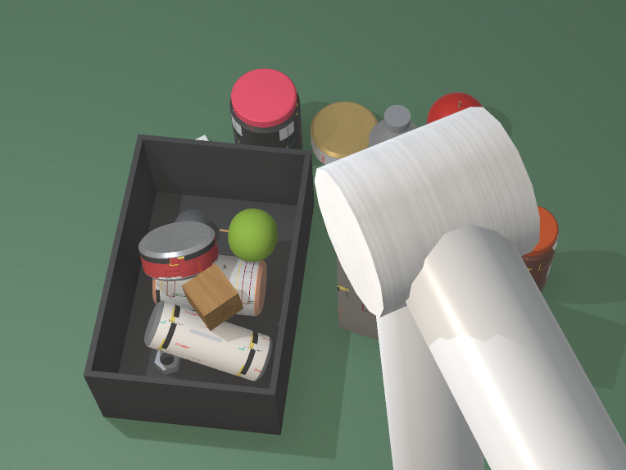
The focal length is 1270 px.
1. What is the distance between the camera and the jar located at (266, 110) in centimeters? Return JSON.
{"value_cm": 147.7}
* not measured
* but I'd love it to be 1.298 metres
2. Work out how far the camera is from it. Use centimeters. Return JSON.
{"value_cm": 147.7}
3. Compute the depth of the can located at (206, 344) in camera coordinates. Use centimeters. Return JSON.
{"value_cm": 139.1}
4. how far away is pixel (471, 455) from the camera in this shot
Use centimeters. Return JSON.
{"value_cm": 90.3}
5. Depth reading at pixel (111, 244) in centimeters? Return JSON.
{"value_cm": 153.9}
